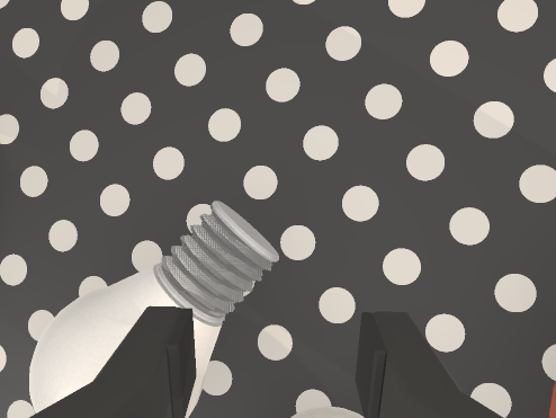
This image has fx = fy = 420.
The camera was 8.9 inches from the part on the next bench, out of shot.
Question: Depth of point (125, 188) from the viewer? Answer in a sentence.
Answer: I'd estimate 6.1 inches.

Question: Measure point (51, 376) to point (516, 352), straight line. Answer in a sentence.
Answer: It's about 5.2 inches.

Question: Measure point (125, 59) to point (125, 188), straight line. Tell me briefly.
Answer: Roughly 1.9 inches.

